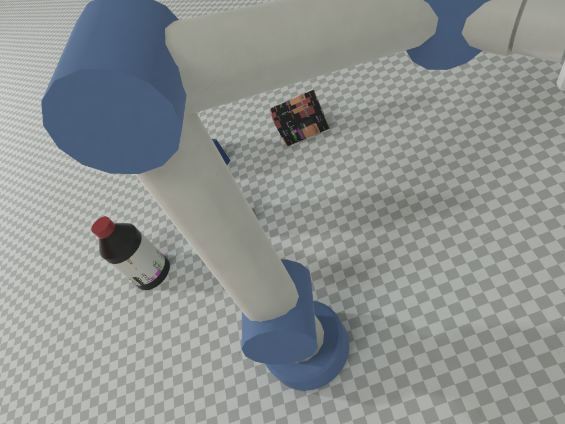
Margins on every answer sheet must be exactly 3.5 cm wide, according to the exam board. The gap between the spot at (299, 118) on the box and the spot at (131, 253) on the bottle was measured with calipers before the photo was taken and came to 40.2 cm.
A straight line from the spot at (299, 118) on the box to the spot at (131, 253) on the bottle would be 40.2 cm long.
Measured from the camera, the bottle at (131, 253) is 85.1 cm away.
